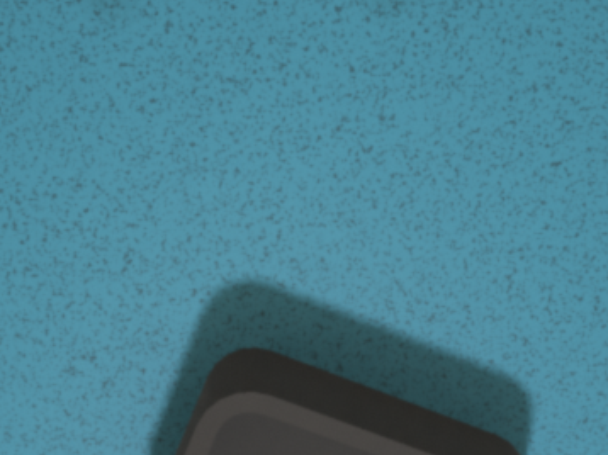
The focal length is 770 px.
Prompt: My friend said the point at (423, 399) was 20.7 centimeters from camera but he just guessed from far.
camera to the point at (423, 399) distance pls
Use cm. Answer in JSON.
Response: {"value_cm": 28.2}

